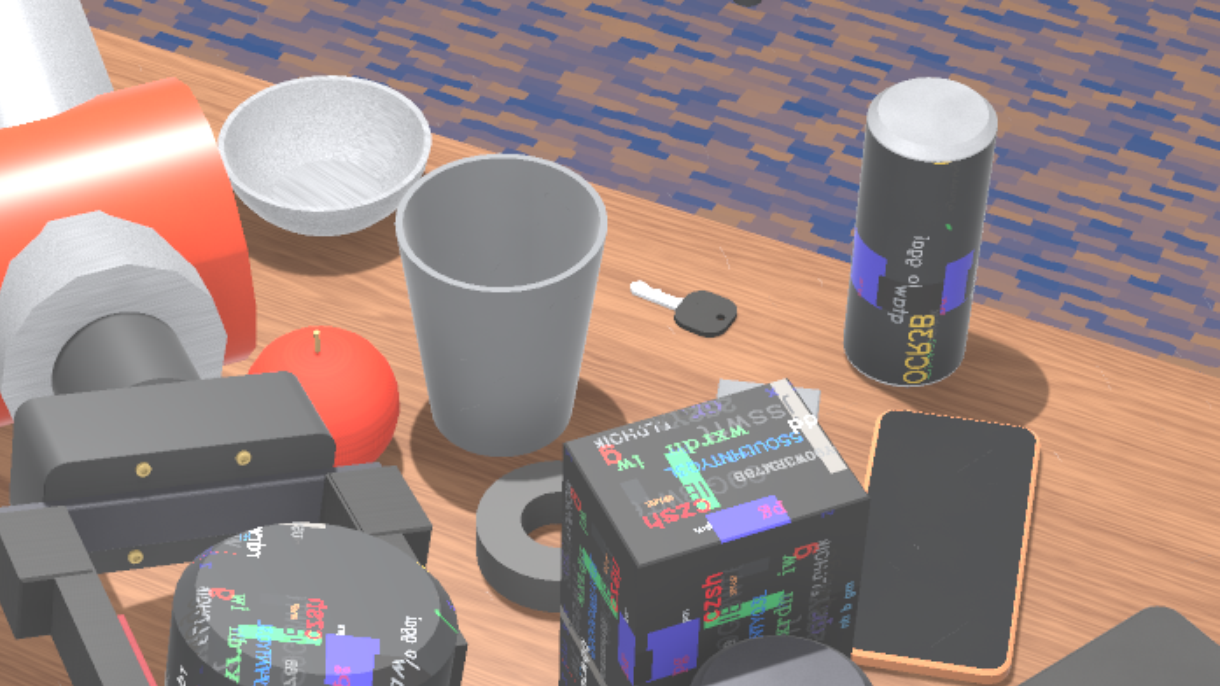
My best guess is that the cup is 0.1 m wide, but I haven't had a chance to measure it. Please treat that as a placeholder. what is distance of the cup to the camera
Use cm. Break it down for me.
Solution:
True size: about 7.5 cm
Opposite edges: (410, 305), (592, 305)
Size in the image = 592 - 410 = 182 px
Focal length: about 3080 px
Distance from the camera = focal length * true size / size in the image = 3080 * 7.5 / 182 = 126.9 cm
